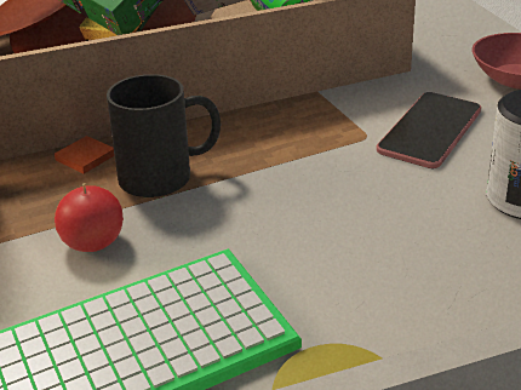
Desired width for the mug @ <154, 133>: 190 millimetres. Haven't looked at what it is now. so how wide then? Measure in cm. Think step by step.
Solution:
Distance from the camera: about 84.1 cm
Endpoints: (113, 140), (219, 126)
Apparent size = sqrt((219 - 113)^2 + (140 - 126)^2) = 107 px
Focal length: about 810 px
Actual size = distance from the camera * apparent size / focal length = 84.1 * 107 / 810 = 11.1 cm
